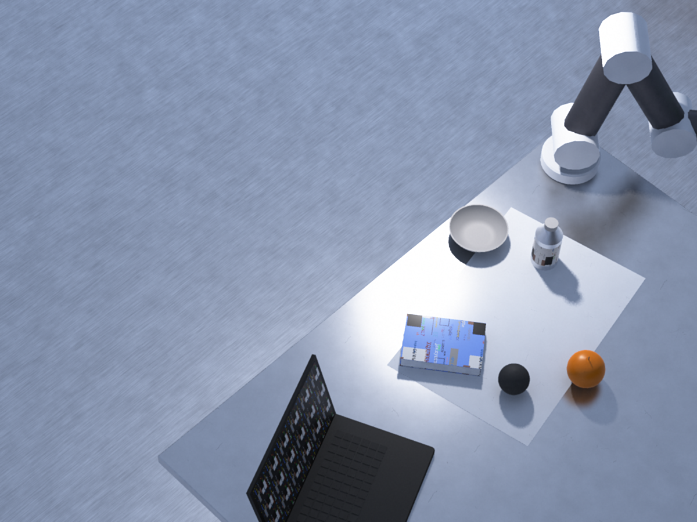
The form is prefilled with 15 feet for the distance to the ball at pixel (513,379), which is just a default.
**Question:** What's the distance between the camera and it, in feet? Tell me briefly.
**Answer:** It's roughly 11.3 feet from the lens.

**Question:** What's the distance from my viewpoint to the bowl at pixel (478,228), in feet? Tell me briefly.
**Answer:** That's 12.3 feet.

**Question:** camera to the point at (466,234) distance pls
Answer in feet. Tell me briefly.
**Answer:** 12.3 feet, roughly.

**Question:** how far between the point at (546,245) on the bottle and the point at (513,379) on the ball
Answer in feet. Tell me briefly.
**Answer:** ~1.1 feet

